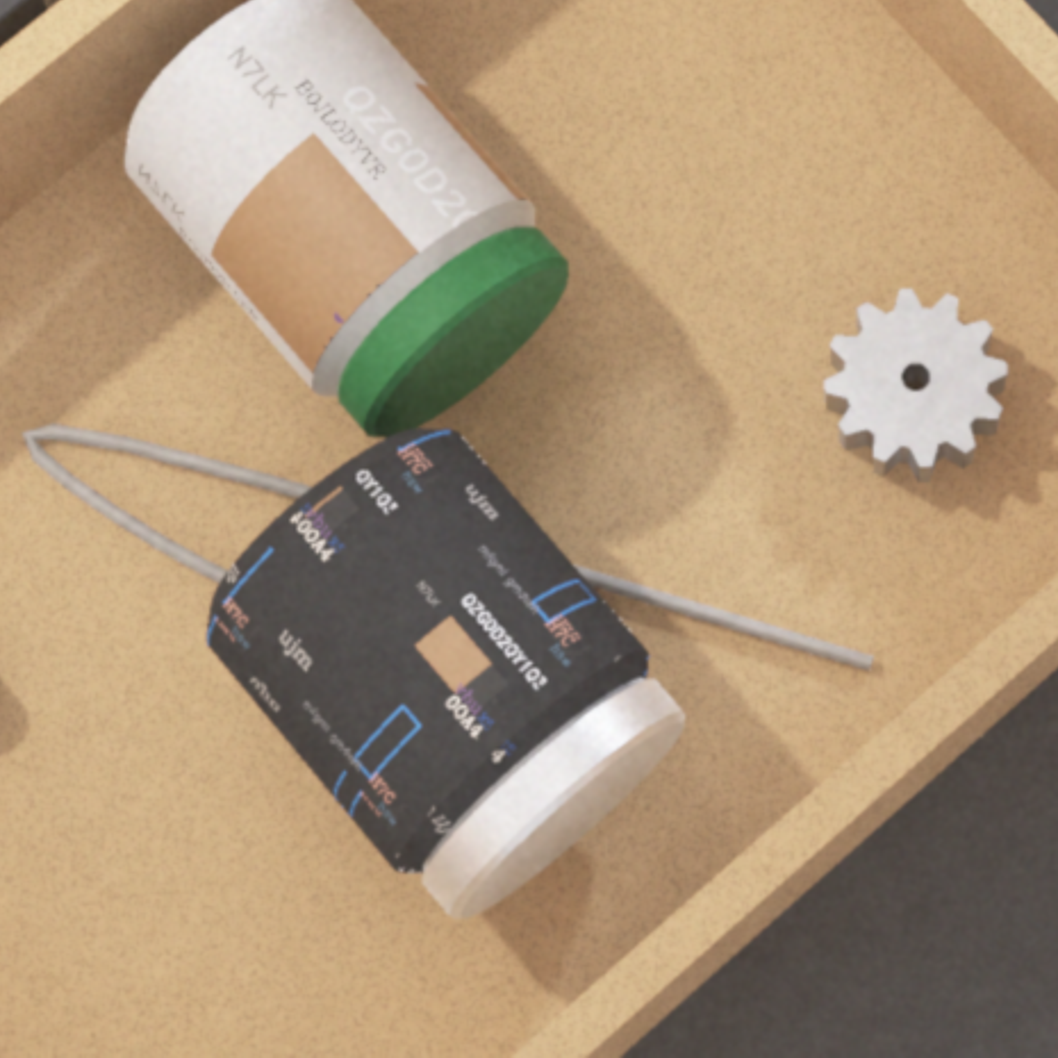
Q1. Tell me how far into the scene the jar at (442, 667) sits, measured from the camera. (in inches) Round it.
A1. Estimated at 34 inches.

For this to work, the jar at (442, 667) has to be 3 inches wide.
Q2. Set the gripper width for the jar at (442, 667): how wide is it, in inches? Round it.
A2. Close to 5 inches.

